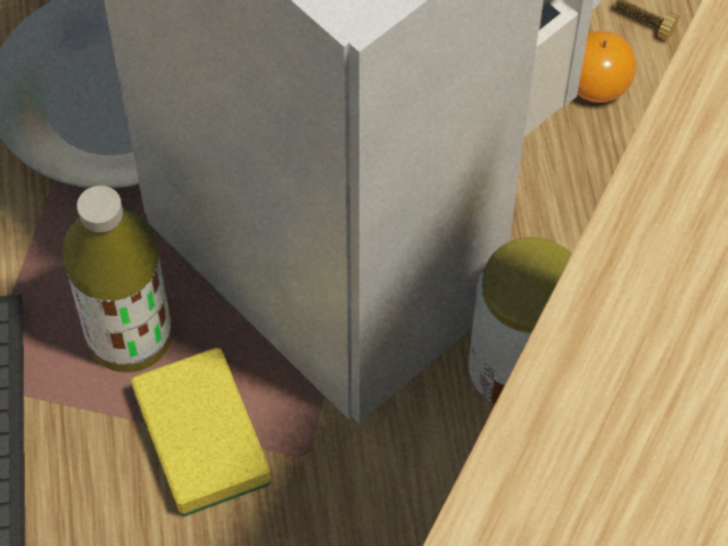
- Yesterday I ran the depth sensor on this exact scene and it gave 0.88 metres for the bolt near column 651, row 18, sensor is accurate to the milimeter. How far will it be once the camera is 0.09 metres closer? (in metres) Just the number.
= 0.79
